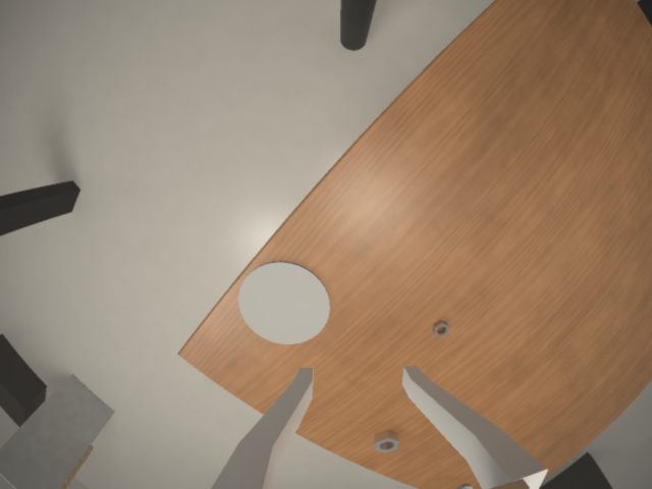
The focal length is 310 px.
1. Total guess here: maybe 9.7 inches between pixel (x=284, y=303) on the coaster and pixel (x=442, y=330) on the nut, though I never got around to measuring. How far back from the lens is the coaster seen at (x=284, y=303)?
12.1 inches
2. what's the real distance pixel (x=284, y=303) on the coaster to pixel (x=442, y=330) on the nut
6.9 inches
